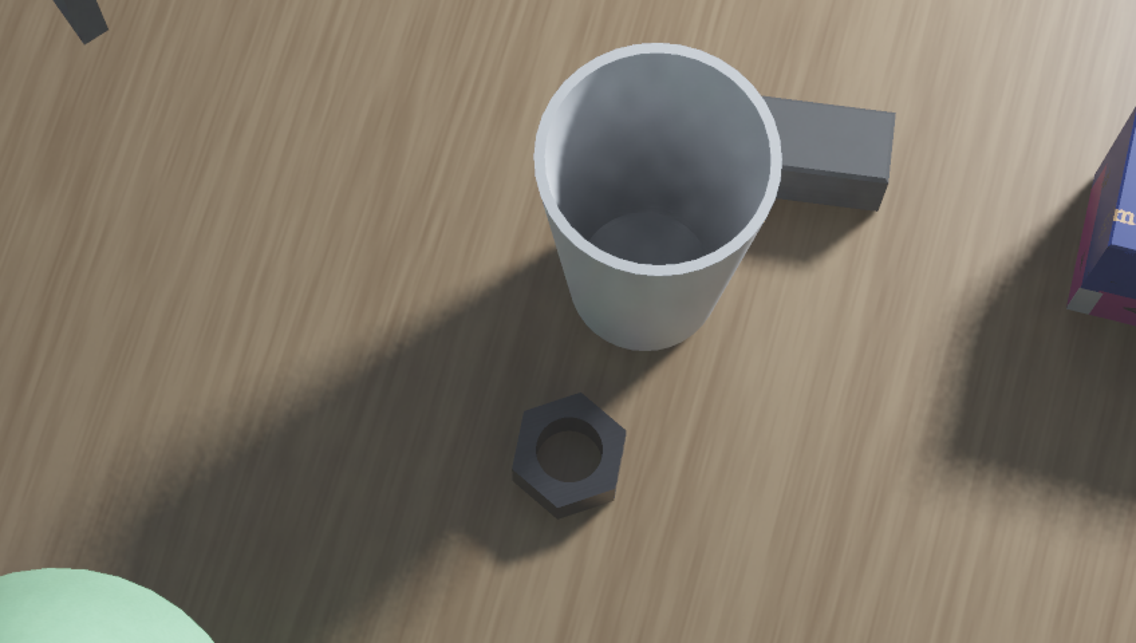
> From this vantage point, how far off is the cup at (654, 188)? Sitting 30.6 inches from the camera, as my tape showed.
30.6 inches.
